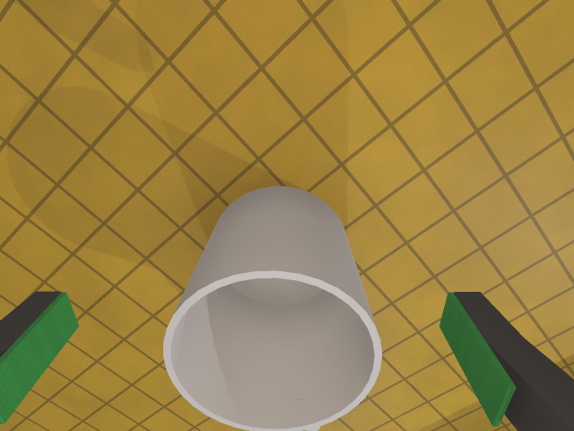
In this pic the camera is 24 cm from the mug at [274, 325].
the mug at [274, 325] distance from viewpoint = 24 cm.
